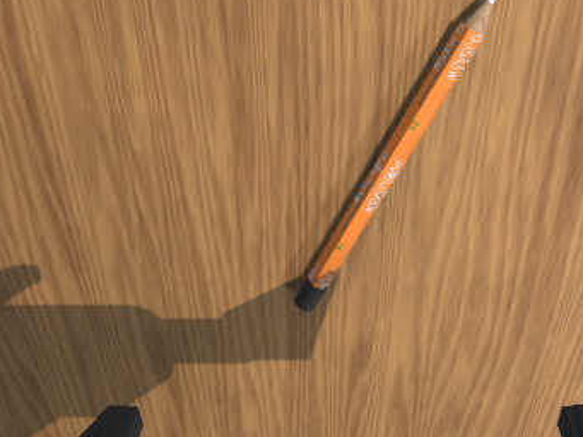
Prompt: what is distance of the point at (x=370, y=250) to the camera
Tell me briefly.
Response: The depth of the point at (x=370, y=250) is 9.8 inches.

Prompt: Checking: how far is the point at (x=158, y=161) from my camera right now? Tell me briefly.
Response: The range from the camera to the point at (x=158, y=161) is 9.1 inches.

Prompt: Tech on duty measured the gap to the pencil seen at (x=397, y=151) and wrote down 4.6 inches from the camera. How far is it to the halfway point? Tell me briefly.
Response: That comes to 2.3 inches.

